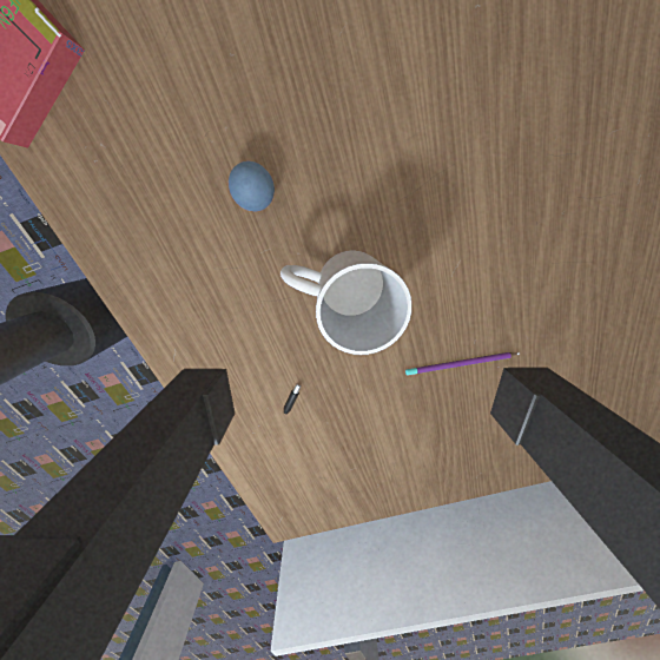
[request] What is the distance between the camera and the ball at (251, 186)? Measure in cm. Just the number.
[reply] 21.3
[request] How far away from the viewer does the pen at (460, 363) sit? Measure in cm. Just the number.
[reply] 32.5
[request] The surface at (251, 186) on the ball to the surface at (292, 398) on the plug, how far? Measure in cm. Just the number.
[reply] 24.5
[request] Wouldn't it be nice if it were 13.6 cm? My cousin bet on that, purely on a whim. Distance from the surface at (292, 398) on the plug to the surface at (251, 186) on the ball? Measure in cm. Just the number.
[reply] 24.5
